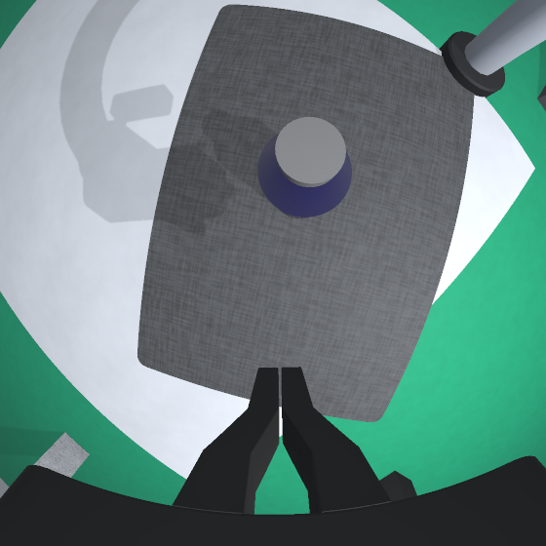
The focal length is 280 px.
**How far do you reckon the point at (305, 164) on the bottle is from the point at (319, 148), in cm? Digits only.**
0.9

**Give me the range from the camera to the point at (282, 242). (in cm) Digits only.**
28.7

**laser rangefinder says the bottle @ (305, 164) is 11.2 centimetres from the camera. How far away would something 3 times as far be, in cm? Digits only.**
33.6

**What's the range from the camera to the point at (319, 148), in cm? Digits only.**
11

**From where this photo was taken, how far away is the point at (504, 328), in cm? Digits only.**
91.8

